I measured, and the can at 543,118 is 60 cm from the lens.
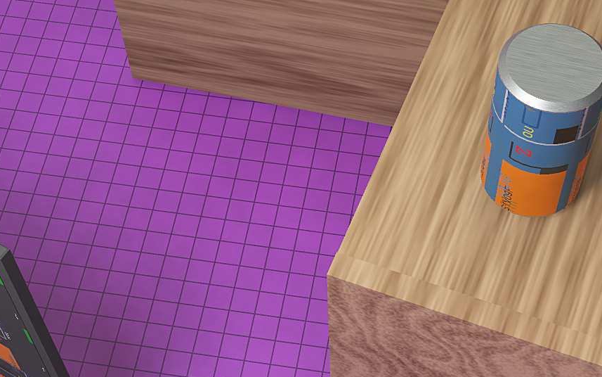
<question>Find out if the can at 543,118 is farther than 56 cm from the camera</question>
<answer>yes</answer>
